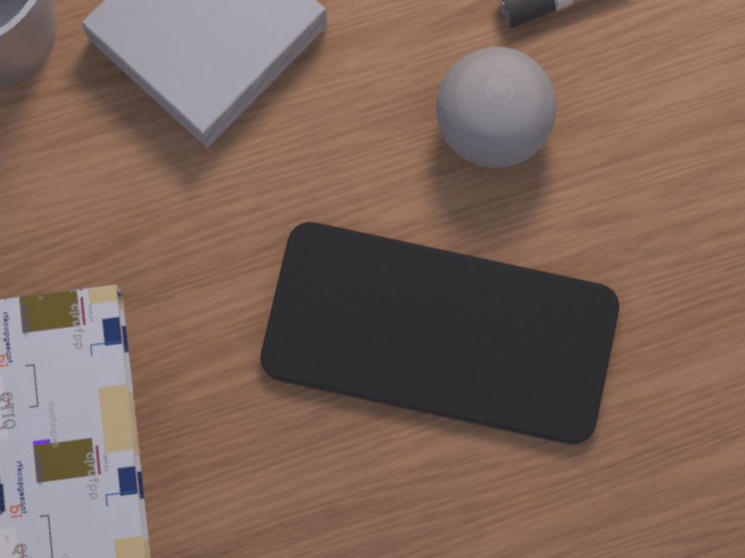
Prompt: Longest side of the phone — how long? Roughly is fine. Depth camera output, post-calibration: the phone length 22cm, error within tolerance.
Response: 22cm.

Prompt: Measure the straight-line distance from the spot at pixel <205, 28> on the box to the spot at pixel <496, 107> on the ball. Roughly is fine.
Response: About 20cm.

